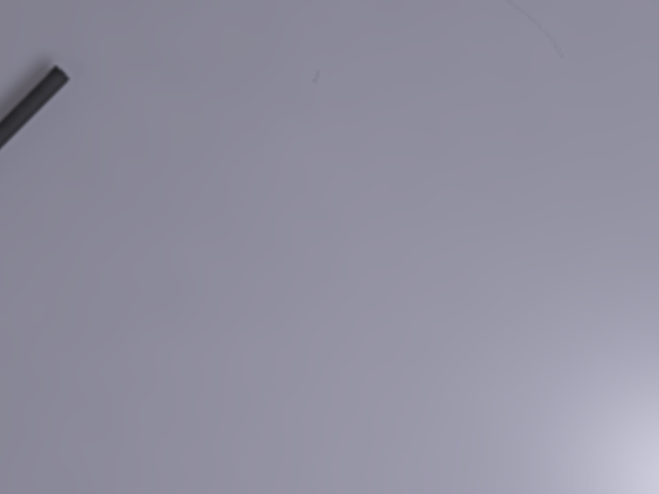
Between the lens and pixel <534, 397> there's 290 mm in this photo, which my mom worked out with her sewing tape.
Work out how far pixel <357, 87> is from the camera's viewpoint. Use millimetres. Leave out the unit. 270
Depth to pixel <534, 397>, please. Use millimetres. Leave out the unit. 290
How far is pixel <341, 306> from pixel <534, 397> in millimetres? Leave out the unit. 62
